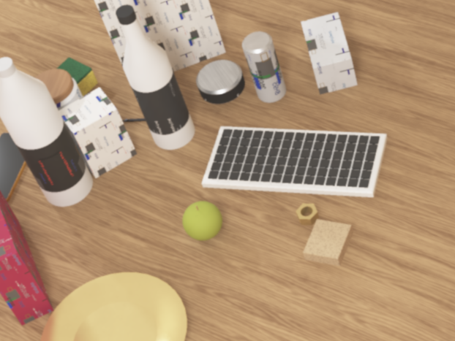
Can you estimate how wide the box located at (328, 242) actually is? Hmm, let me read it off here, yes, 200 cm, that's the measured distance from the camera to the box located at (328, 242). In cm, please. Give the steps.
Distance = 200.0 cm (given)
Edges: (310, 235), (346, 249)
Size in pixels = sqrt((346 - 310)^2 + (249 - 235)^2) = 39 px
Focal length: about 1250 px
Actual size = distance * size in pixels / focal length = 200.0 * 39 / 1250 = 6.2 cm
